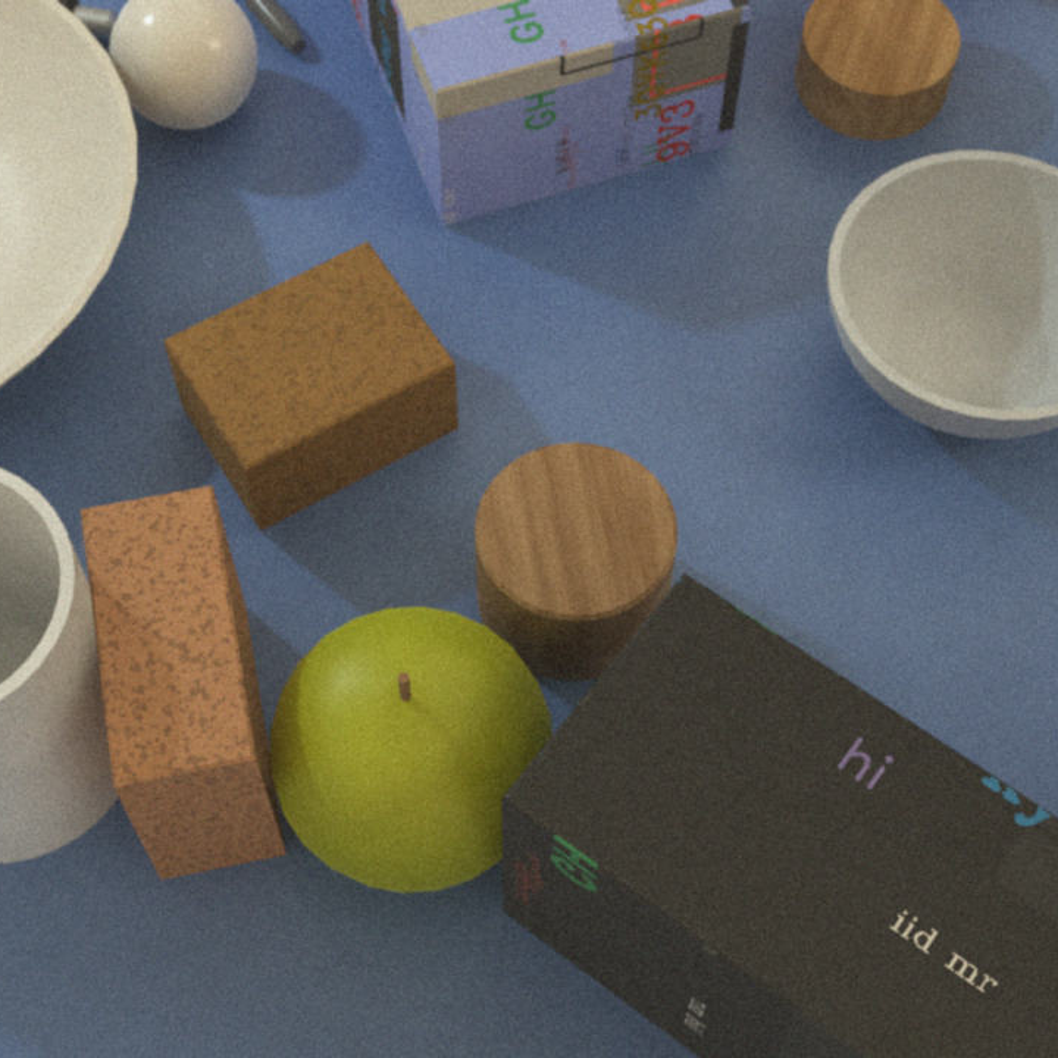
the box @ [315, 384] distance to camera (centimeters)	49.9
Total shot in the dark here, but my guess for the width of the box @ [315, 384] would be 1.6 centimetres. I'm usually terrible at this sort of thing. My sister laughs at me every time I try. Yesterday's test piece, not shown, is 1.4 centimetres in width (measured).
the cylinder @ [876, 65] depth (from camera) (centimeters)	56.8
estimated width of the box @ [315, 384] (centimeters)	6.6
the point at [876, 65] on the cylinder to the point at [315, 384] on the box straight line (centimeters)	19.8
